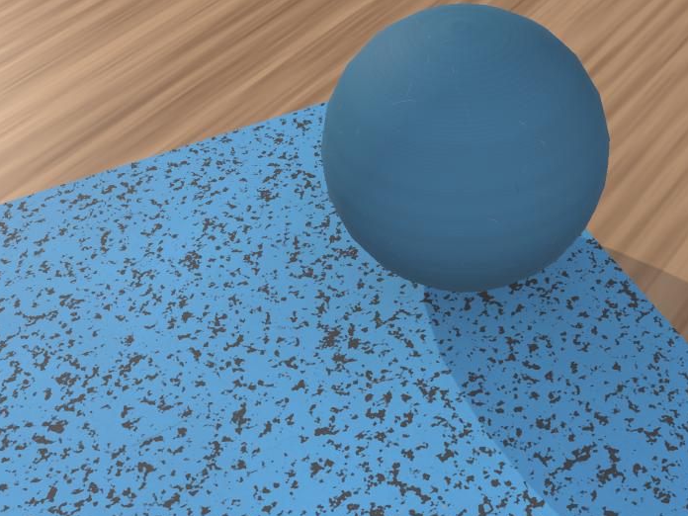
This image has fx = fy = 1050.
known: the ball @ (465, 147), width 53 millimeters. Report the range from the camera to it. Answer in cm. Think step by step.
Real size ~ 5.3 cm (from the question)
Edges: (360, 51), (570, 244)
Size in pixels = sqrt((570 - 360)**2 + (244 - 51)**2) = 285 px
Distance from the camera = focal length * real size / size in pixels = 1050 * 5.3 / 285 = 19.5 cm
